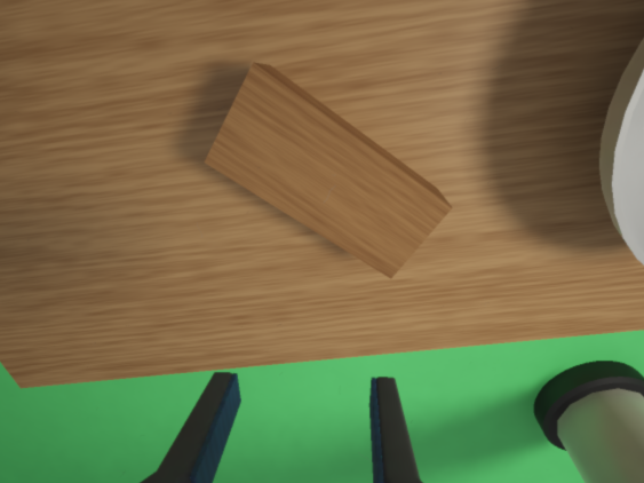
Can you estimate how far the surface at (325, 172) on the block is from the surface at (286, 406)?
around 22 centimeters

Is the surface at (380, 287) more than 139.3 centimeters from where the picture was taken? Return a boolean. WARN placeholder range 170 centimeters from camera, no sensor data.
false

